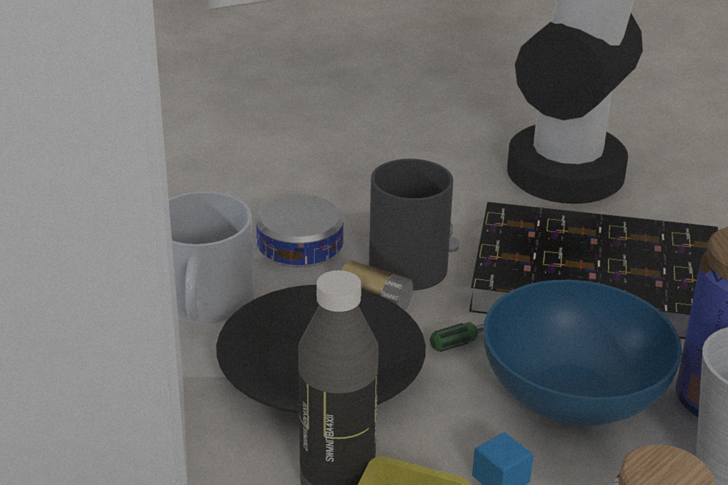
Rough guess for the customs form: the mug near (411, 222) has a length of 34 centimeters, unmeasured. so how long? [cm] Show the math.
Depth ~ 111.8 cm
Endpoints: (408, 278), (412, 159)
Span in pixels = sqrt((412 - 408)**2 + (278 - 159)**2) = 119 px
Focal length ~ 1200 px
Physical span = depth * span in pixels / focal length = 111.8 * 119 / 1200 = 11.1 cm
